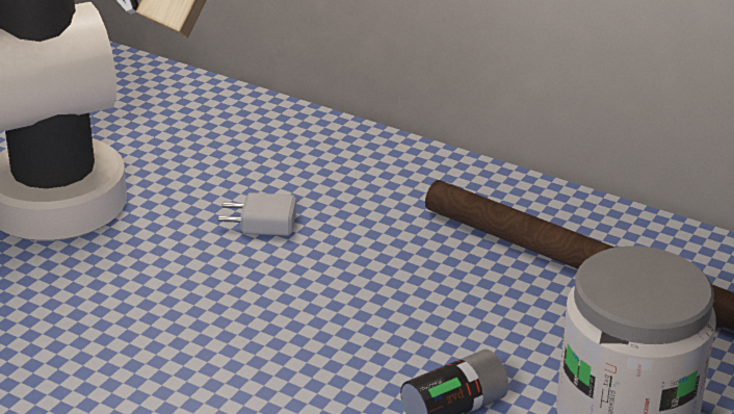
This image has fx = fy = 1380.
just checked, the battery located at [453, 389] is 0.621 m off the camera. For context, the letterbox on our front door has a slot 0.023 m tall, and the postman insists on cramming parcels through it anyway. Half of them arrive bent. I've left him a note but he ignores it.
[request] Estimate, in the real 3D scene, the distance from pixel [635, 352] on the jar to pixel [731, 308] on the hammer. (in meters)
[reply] 0.123
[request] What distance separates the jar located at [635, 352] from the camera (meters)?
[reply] 0.578
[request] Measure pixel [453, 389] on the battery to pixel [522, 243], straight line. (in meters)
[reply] 0.142
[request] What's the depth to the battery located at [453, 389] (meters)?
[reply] 0.621
